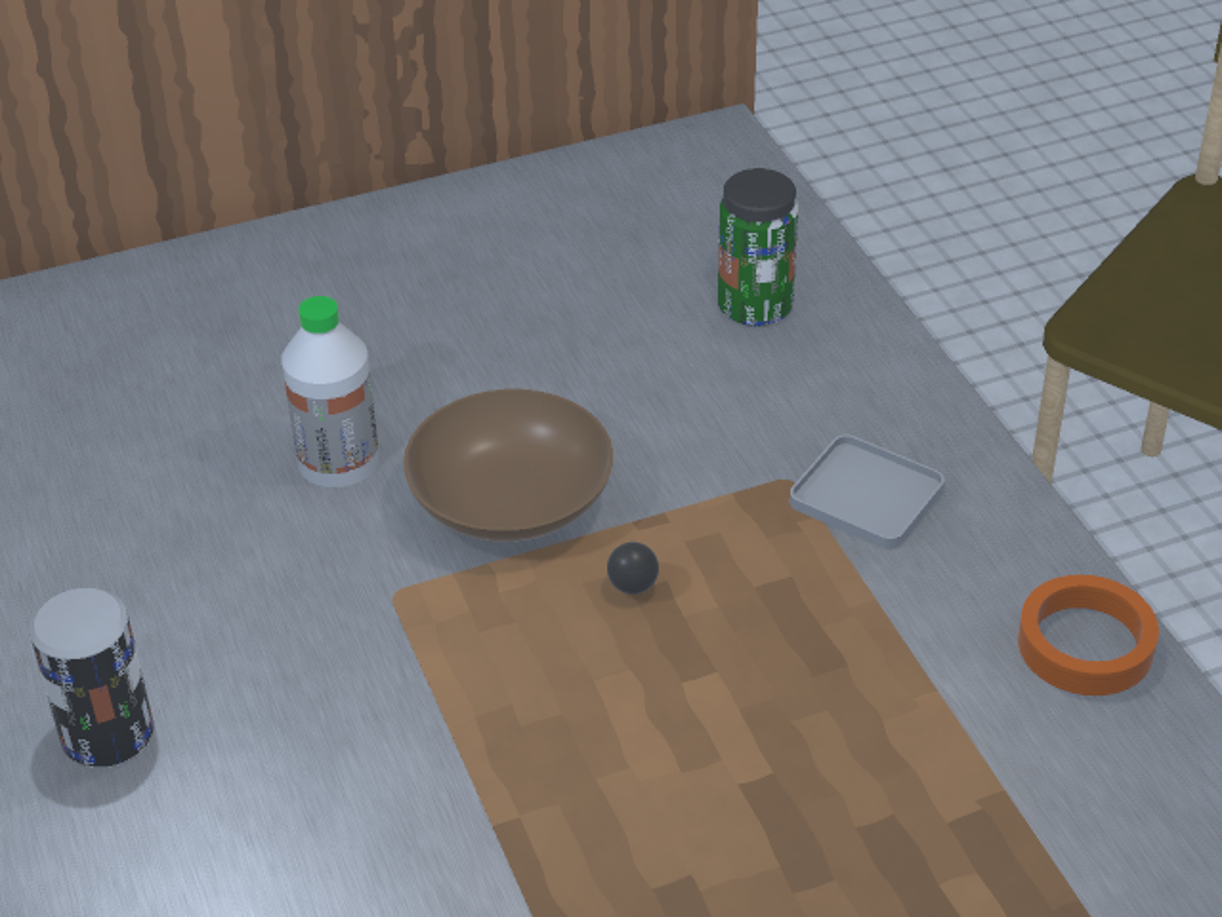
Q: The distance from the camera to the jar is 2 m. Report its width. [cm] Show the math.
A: Distance = 200.0 cm (given)
Edges: (720, 245), (795, 248)
Span in pixels = √((795 − 720)² + (248 − 245)²) = 75 px
Focal length ≈ 2180 px
Actual span = distance × span in pixels ÷ focal length = 200.0 × 75 ÷ 2180 = 6.9 cm
